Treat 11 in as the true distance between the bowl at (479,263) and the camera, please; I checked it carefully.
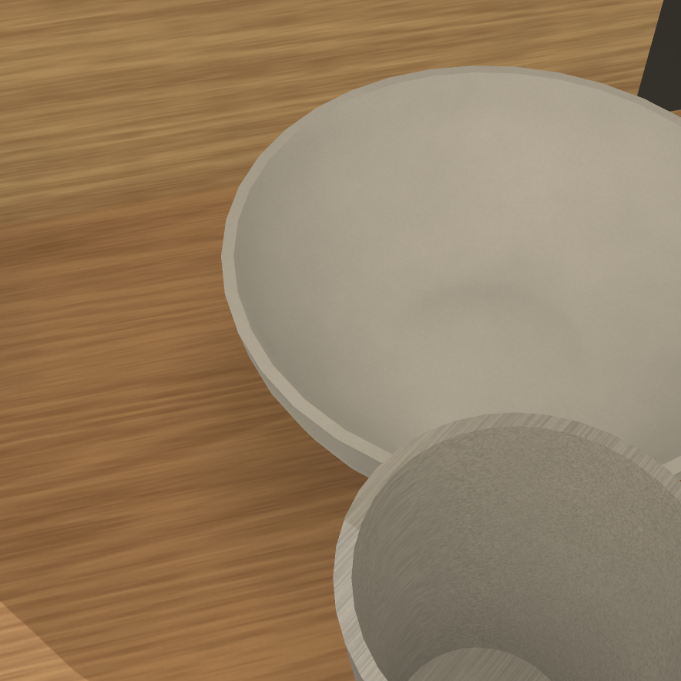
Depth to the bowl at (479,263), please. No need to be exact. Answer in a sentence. The depth of the bowl at (479,263) is 11 in.
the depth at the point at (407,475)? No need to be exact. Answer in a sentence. The point at (407,475) has a depth from the camera of 7 in.
